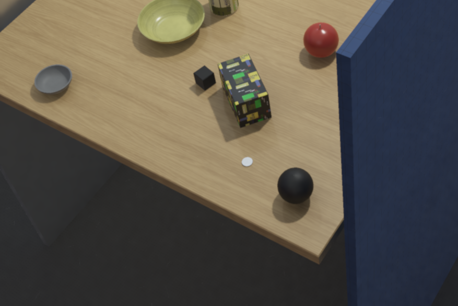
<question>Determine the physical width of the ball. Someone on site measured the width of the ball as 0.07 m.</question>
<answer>0.07 m wide.</answer>
